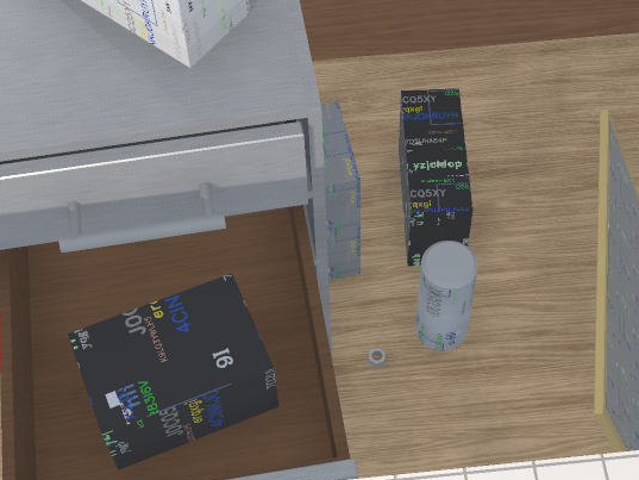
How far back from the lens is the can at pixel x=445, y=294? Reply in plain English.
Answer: It's about 1.116 metres away.
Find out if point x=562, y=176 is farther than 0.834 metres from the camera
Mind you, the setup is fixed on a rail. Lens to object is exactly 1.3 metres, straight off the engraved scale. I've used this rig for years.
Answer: yes
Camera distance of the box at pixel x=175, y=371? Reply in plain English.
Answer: That's 0.799 metres.
